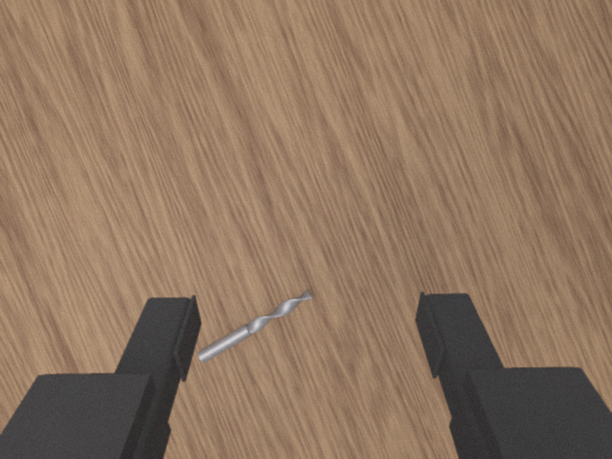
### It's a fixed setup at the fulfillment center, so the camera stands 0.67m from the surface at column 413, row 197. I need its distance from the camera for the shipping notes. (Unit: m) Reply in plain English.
That's 0.67m.

